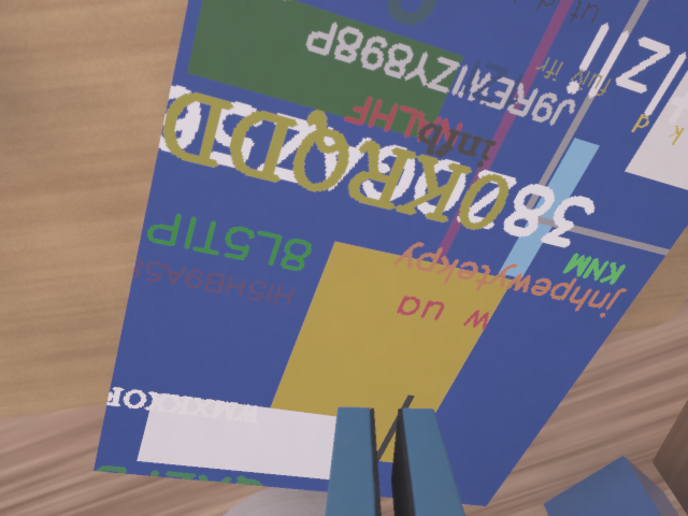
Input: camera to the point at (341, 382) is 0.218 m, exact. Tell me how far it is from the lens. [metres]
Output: 0.218
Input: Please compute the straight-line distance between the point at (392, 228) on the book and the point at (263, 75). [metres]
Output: 0.059
